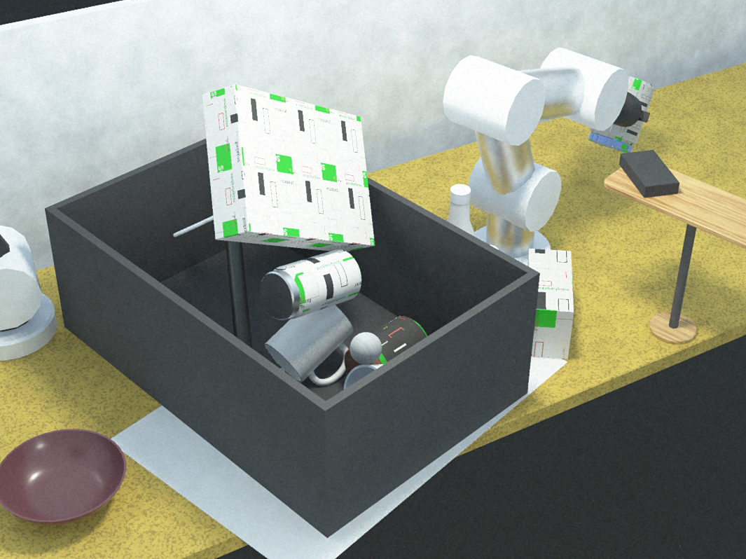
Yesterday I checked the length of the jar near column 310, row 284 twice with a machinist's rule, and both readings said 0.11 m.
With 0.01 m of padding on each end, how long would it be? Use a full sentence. It works out to 0.13 m.
